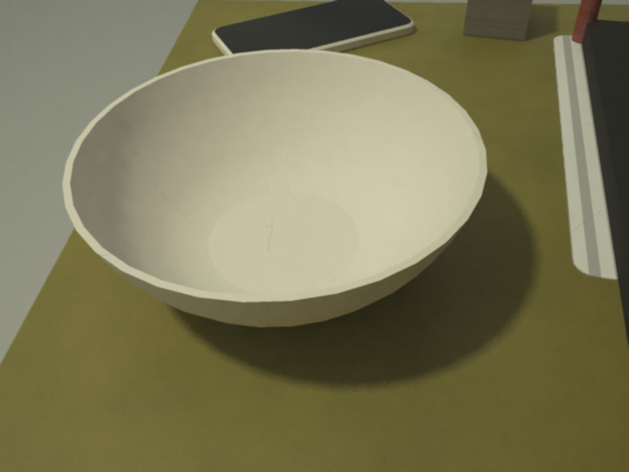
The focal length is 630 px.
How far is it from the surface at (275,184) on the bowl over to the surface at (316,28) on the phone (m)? roughly 0.182 metres
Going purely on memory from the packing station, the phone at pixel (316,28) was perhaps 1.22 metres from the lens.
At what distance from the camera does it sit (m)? roughly 0.467 metres
